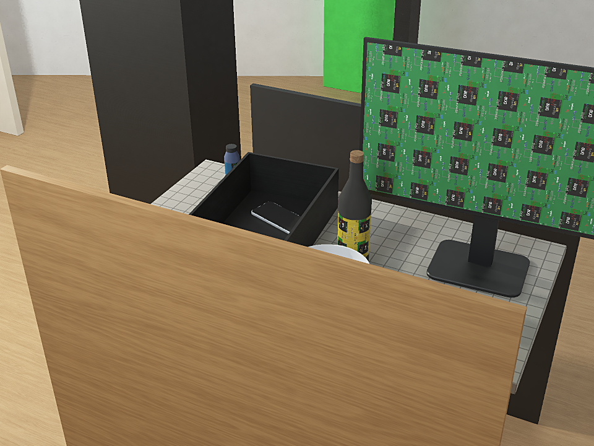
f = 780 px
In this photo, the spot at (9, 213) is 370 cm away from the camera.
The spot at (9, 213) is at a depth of 370 cm.
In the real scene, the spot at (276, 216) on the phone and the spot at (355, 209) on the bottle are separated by 33 cm, point to point.
